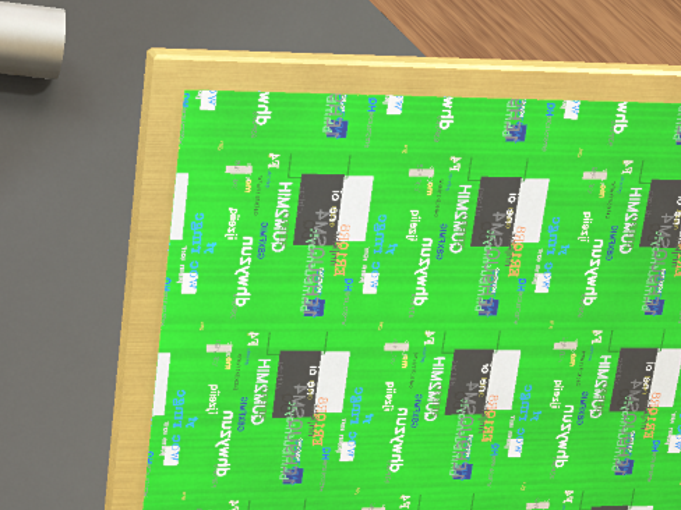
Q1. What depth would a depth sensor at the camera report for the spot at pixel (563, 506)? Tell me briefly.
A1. 658 mm, roughly.

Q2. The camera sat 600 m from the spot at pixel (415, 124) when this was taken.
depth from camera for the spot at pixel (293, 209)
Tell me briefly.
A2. 595 mm or so.

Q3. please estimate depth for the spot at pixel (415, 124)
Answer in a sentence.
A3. 600 m can't be right. It looks like about 596 mm.

